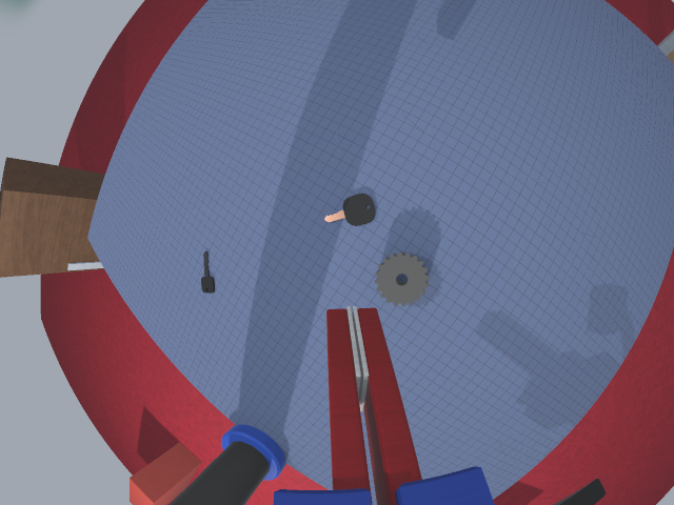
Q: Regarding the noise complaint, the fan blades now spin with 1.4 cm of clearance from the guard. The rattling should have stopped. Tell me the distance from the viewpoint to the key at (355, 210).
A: 23.5 cm
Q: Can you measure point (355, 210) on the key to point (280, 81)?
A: 17.7 cm
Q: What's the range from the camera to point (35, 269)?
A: 93.5 cm
